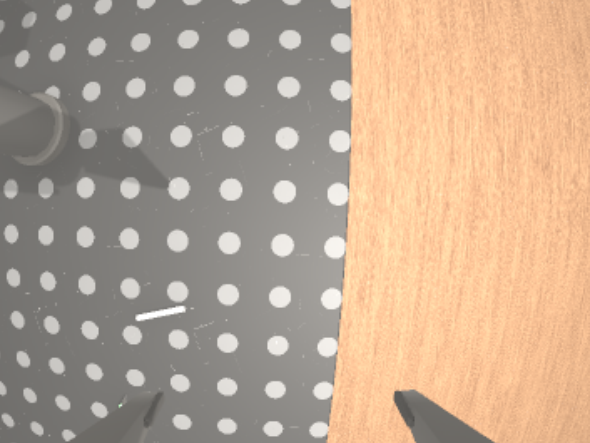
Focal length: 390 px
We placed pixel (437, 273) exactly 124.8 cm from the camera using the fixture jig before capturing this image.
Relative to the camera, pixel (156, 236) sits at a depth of 40.5 cm.
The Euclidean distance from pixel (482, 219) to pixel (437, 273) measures 24.8 cm.
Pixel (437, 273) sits 124.8 cm from the camera.
